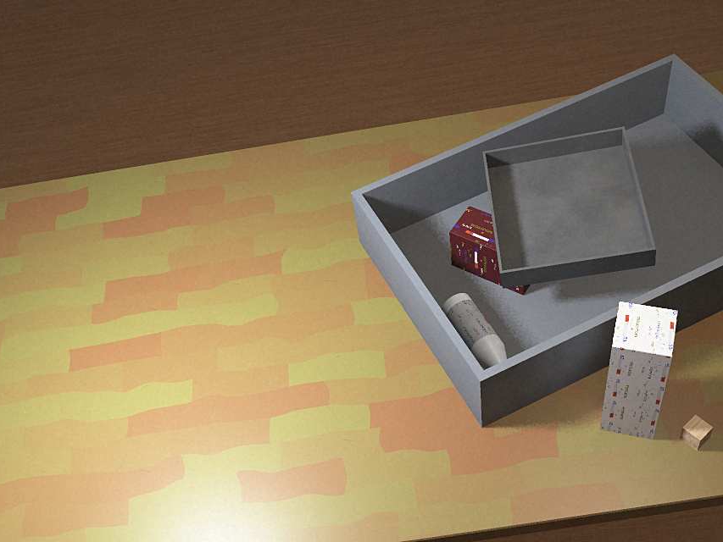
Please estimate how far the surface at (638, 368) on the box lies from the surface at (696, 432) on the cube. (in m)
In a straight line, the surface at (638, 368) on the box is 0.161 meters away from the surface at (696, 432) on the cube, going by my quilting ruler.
0.161
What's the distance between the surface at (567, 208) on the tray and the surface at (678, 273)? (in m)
0.2
